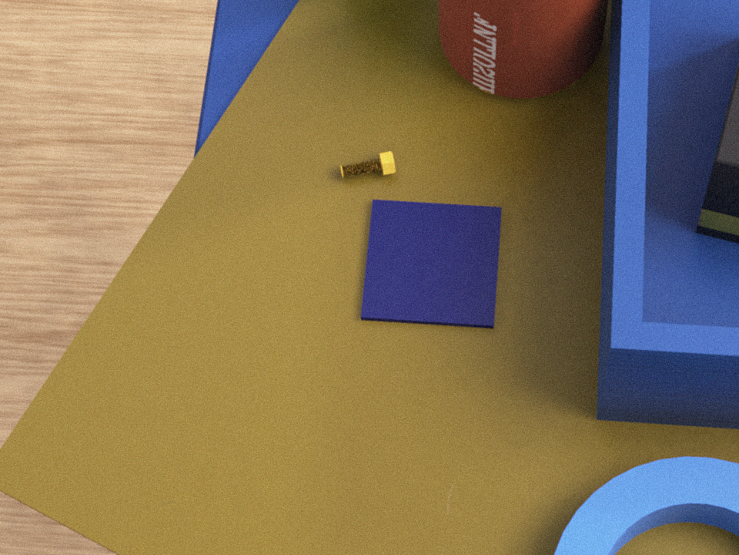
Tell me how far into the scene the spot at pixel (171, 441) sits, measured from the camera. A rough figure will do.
72 centimetres
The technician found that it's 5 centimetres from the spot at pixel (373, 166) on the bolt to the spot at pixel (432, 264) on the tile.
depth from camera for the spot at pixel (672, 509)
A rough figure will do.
65 centimetres
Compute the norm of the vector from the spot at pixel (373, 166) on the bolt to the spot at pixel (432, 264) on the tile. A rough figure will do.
5 centimetres
